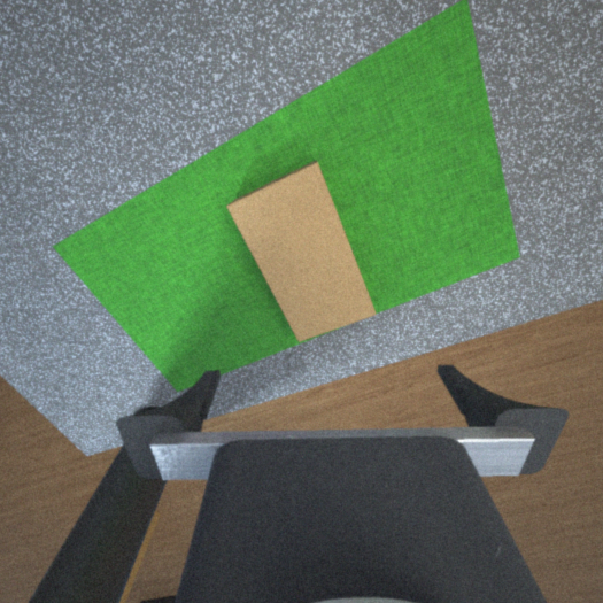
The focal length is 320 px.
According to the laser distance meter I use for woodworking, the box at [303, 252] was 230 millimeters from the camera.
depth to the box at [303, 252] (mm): 230
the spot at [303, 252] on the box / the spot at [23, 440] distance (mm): 1534
